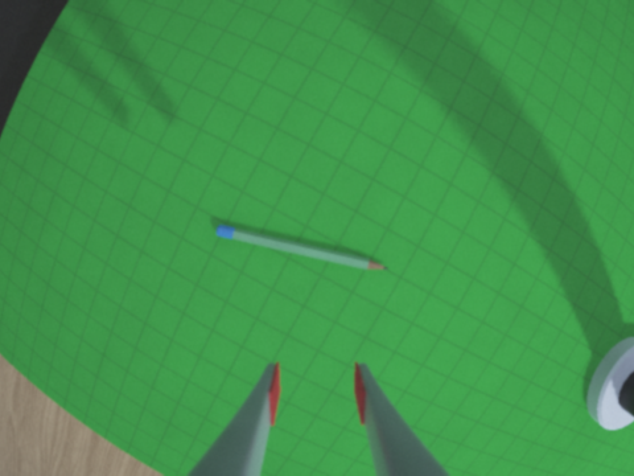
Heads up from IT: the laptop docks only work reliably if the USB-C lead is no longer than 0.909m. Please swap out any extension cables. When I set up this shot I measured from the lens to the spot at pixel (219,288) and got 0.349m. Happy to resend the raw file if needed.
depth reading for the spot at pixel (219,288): 0.349m
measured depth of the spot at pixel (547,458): 0.359m
